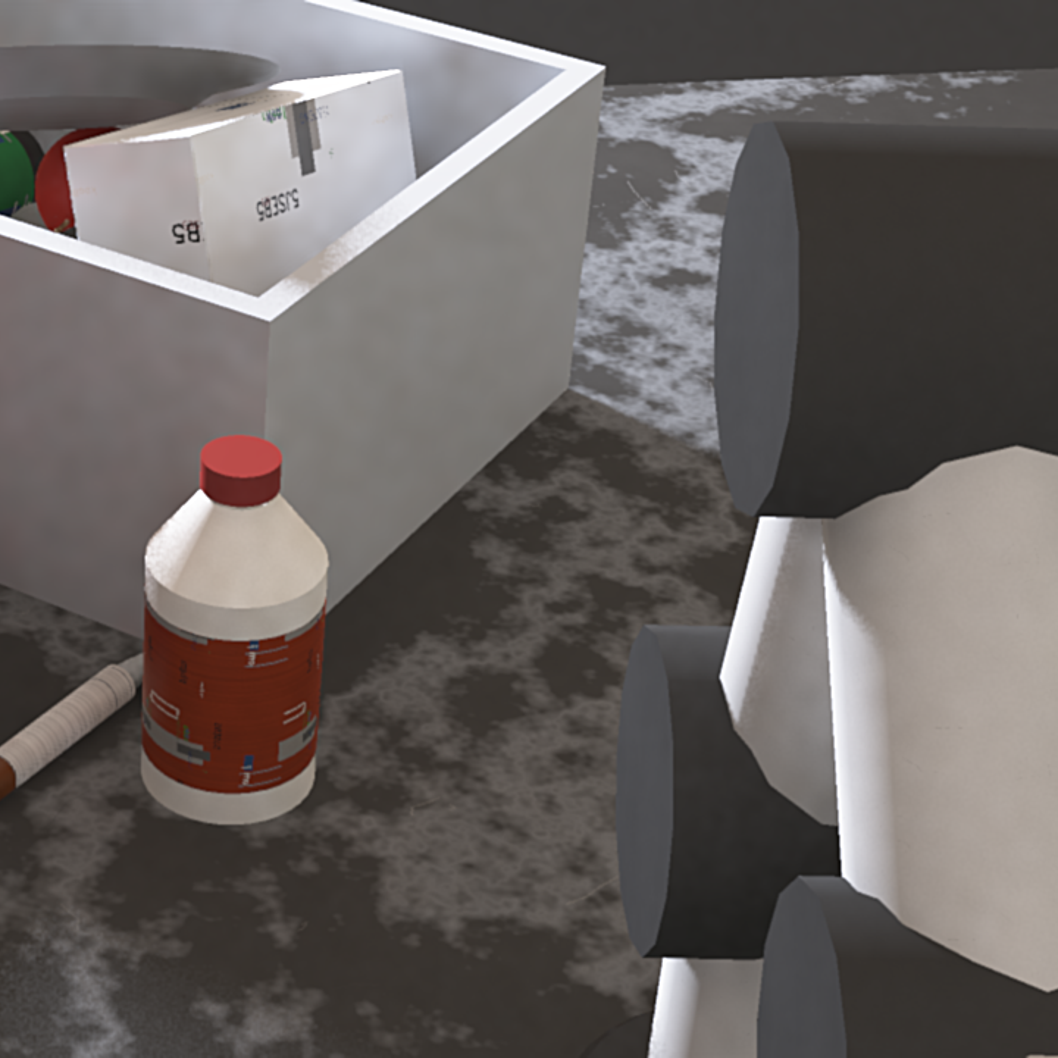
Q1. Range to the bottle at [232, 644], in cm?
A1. 102.2

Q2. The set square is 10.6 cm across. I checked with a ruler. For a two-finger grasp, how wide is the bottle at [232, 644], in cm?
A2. 6.7

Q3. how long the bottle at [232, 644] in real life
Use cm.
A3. 15.4

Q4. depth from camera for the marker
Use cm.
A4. 109

